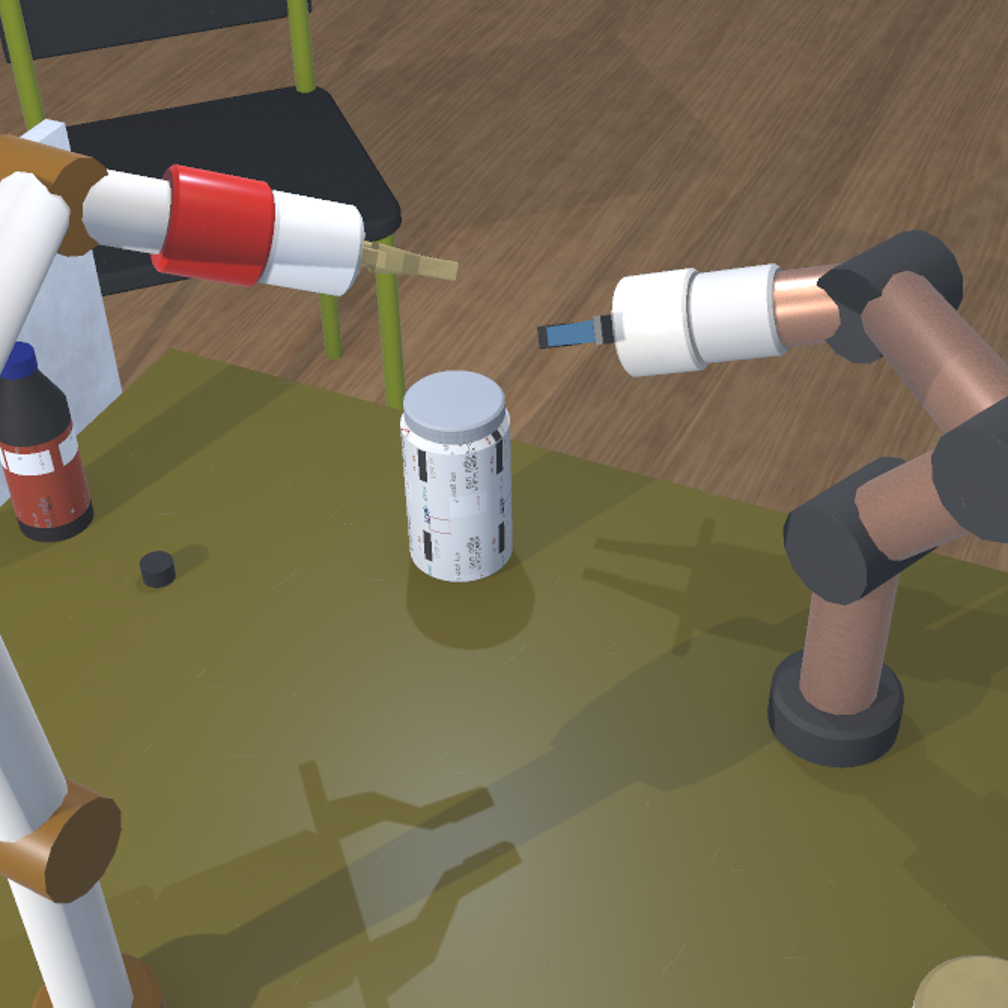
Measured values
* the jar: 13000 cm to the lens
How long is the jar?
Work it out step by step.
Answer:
13000 cm can't be right, so I'll go by the picture.
Distance ≈ 119.1 cm
Endpoints: (453, 370), (460, 581)
Size in the image = √((460 - 453)² + (581 - 370)²) = 211 px
Focal length ≈ 1630 px
Real size = distance · size in the image / focal length = 119.1 · 211 / 1630 = 15.4 cm
